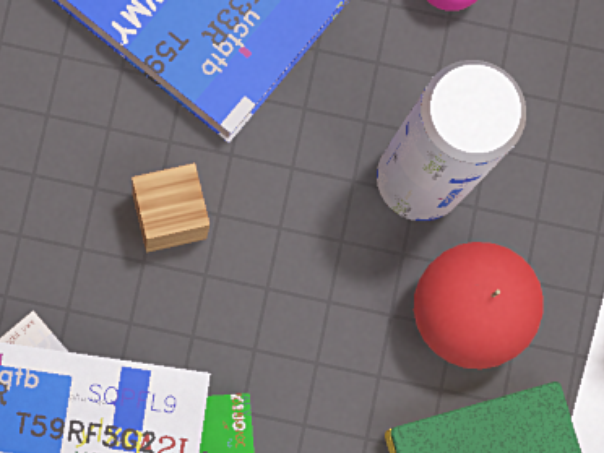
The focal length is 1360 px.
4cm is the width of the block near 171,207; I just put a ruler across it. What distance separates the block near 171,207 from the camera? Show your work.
Physical size ≈ 4.0 cm (from the question)
Edge pixels: (138, 215), (203, 200)
Size in the image = √((203 - 138)² + (215 - 200)²) = 67 px
Depth = focal length · physical size / size in the image = 1360 · 4.0 / 67 = 81.2 cm
